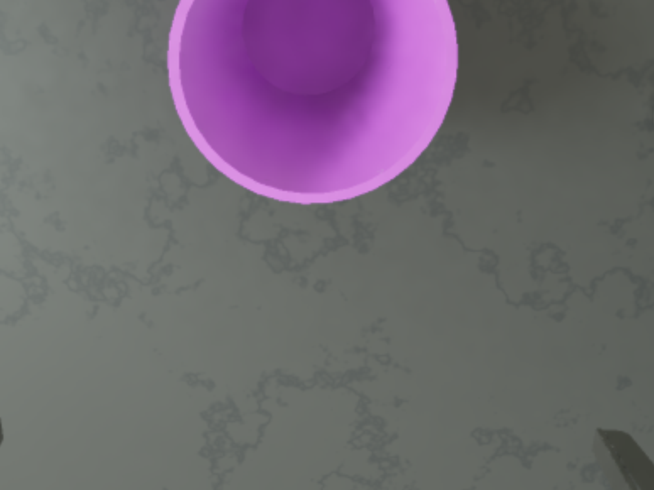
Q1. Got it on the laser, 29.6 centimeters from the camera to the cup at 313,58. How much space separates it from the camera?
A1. 29.6 centimeters

